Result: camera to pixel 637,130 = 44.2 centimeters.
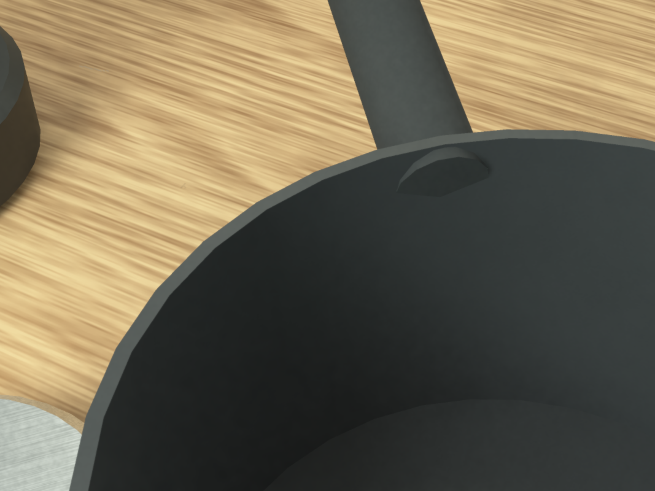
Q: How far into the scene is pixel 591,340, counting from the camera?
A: 31.4 centimeters.
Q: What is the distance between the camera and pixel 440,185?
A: 27.1 centimeters.
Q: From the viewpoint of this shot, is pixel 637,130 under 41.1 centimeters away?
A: No.
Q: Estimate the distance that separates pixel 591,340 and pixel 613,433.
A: 3.6 centimeters.
